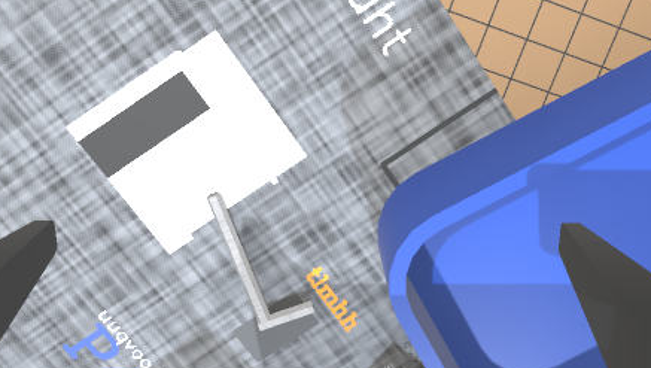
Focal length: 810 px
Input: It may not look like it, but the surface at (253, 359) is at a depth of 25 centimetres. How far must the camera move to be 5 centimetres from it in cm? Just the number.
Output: 20
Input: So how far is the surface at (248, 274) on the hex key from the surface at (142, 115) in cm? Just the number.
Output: 5.5
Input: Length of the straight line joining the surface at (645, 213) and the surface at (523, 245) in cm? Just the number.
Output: 3.7
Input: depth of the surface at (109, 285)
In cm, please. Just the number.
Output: 24.1
